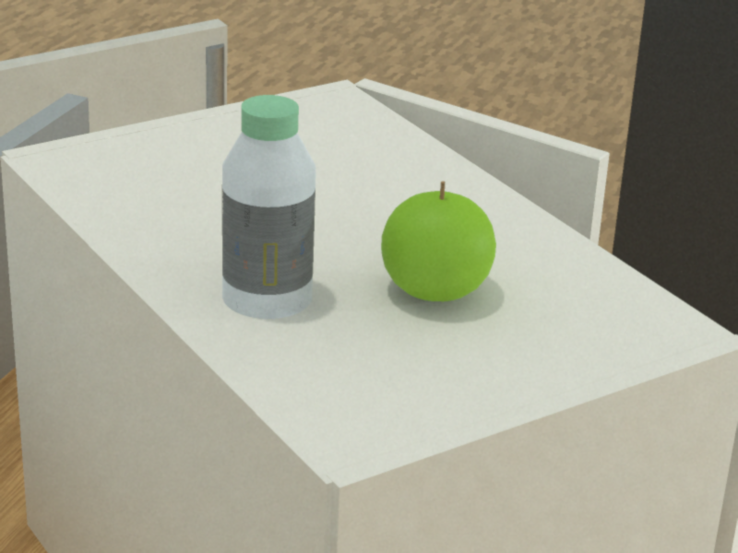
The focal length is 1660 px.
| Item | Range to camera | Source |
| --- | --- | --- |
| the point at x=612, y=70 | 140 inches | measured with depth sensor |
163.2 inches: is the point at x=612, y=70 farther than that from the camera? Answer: no
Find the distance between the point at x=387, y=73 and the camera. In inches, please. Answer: 137.4 inches
